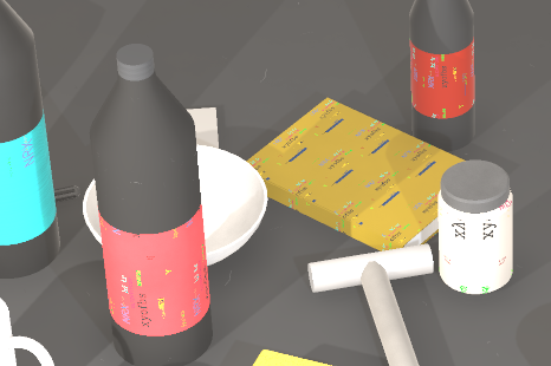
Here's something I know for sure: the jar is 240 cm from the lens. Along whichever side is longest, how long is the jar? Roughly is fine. 11 cm.
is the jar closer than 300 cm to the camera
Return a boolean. True
